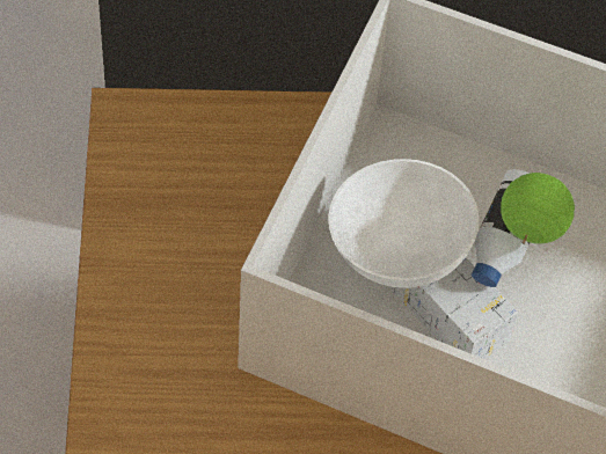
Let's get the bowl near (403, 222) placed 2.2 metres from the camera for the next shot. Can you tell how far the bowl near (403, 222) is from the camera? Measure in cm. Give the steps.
True size ~ 15.3 cm
Opposite edges: (354, 172), (452, 270)
Size in the image = sqrt((452 - 354)**2 + (270 - 172)**2) = 139 px
Focal length ~ 1830 px
Depth = focal length * true size / size in the image = 1830 * 15.3 / 139 = 201.4 cm
